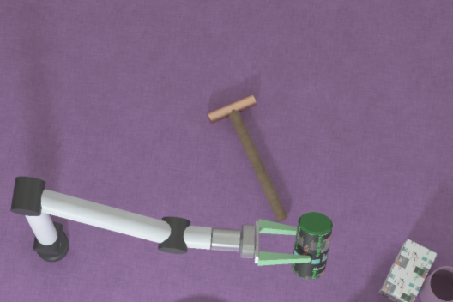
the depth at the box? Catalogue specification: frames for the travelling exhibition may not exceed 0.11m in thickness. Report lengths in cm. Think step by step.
Real size: about 7.2 cm
Endpoints: (392, 266), (423, 281)
Size in the image = sqrt((423 - 392)^2 + (281 - 266)^2) = 34 px
Focal length: about 1260 px
Depth = focal length * real size / size in the image = 1260 * 7.2 / 34 = 266.8 cm
